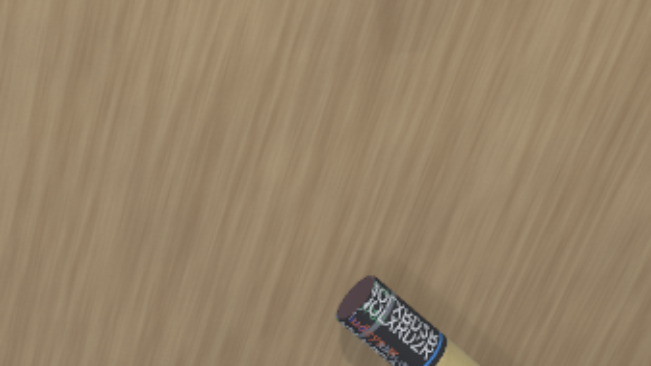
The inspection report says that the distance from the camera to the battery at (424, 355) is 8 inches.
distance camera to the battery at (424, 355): 8 inches
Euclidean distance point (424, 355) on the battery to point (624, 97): 3 inches
